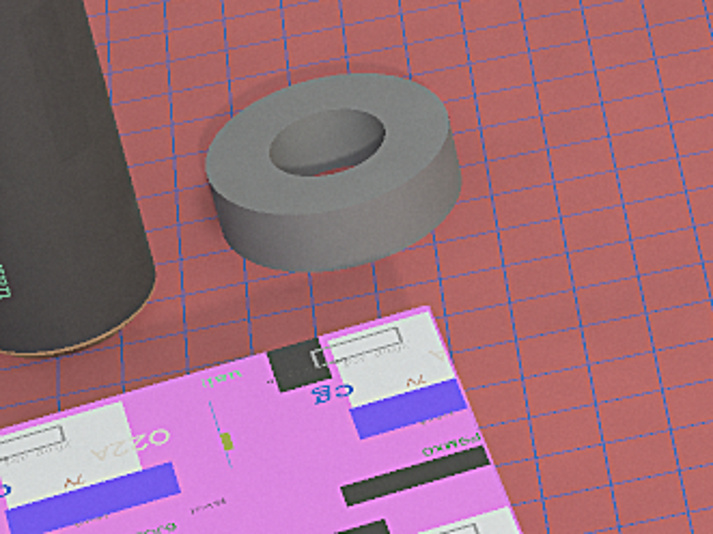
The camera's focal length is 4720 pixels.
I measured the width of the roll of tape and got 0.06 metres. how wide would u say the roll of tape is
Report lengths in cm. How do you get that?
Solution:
Actual size: about 6.0 cm (given)
Answer: 6.0 cm
